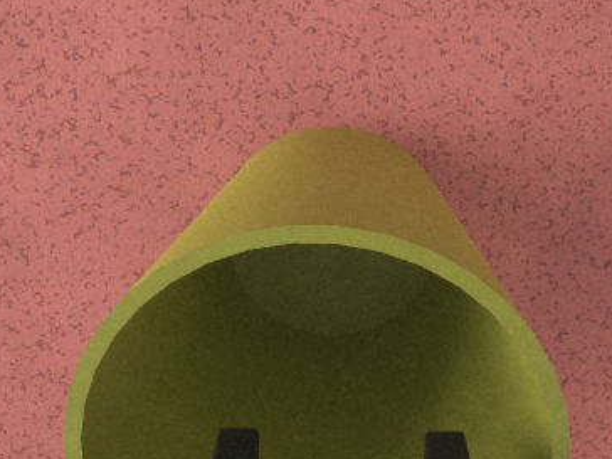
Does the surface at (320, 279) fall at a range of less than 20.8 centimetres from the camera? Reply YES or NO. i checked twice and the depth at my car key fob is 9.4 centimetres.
NO.
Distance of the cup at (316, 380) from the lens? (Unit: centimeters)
25
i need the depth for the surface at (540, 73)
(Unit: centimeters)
24.3
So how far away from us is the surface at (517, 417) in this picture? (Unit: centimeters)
18.7
